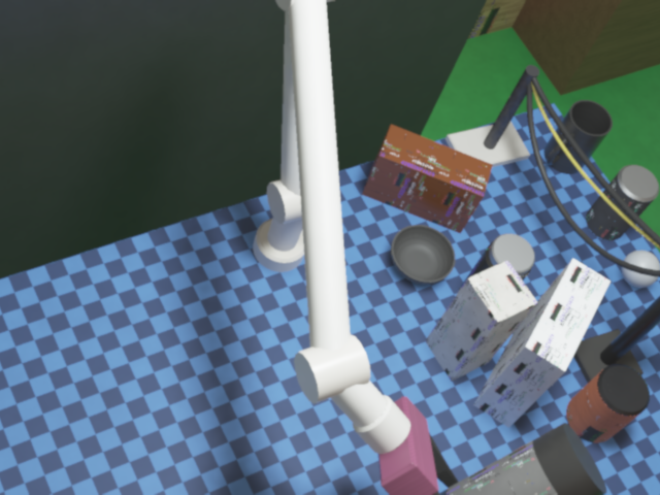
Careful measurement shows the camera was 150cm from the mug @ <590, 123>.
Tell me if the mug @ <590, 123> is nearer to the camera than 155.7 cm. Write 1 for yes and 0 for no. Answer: 1
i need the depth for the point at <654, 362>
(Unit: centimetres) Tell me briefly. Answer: That's 138.4 cm.
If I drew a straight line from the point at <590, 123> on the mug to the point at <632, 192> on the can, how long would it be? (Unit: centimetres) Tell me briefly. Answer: 16.1 cm
